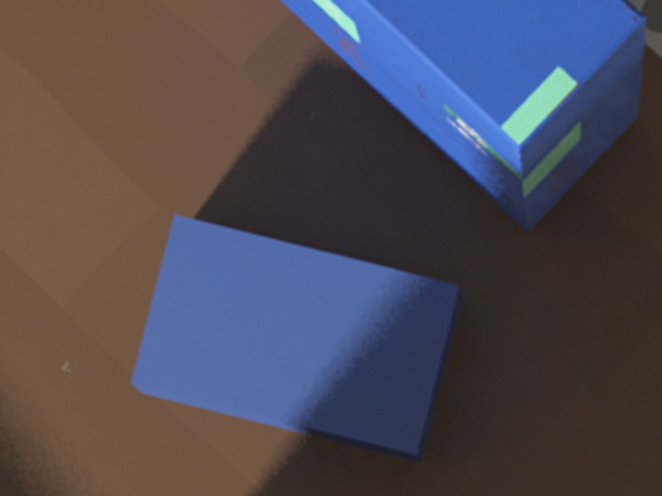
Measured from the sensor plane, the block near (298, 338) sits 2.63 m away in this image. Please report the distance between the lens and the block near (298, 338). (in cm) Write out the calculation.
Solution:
Distance from the camera = 263.0 cm (from the question)
Answer: 263.0 cm
